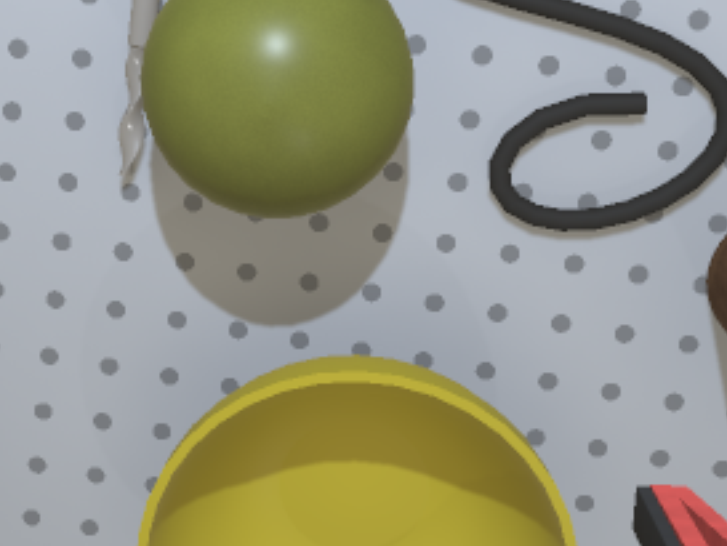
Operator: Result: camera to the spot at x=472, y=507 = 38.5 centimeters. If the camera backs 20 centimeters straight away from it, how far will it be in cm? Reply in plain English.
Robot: That would be 58.5 centimeters.
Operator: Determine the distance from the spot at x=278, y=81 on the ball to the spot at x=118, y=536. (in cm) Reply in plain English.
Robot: It comes to 19.3 centimeters.
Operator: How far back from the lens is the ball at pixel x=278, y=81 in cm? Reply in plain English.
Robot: 27.3 centimeters.
